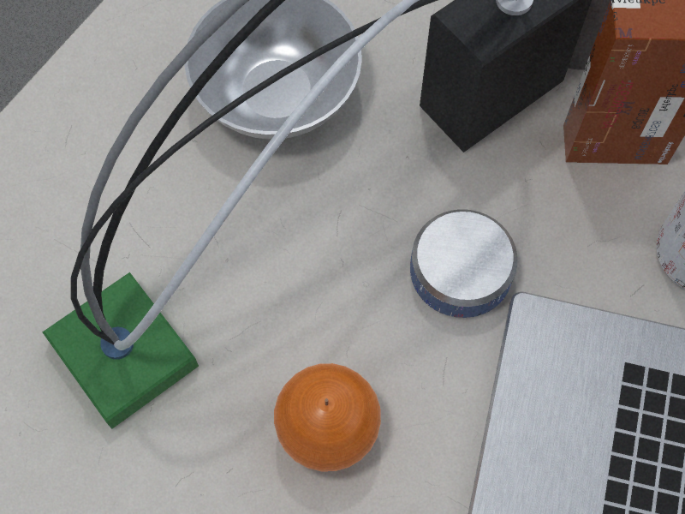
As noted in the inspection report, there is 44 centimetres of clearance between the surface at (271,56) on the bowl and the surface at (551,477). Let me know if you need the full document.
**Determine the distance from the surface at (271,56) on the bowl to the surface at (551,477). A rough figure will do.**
44 centimetres

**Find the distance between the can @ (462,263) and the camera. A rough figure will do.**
83 centimetres

